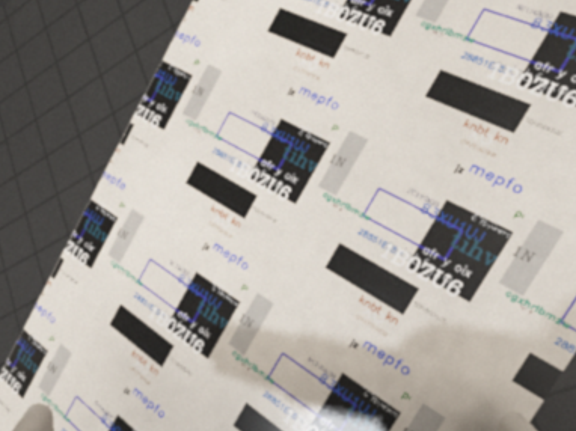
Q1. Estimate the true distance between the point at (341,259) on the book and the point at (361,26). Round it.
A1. about 0.07 m

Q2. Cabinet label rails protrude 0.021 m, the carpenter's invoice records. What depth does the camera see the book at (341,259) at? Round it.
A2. about 0.17 m

